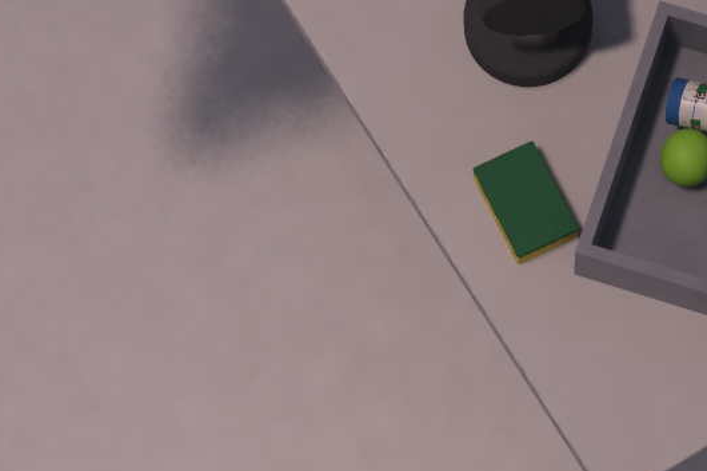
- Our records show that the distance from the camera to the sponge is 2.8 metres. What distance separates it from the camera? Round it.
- 2.8 metres
